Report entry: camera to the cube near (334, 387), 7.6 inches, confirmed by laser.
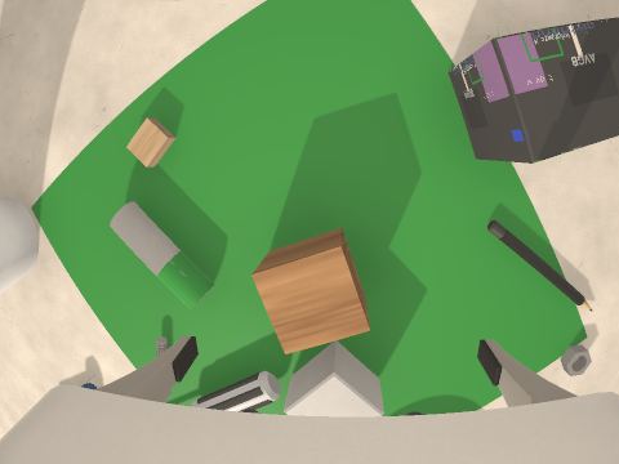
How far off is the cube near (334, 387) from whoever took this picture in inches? 7.6 inches
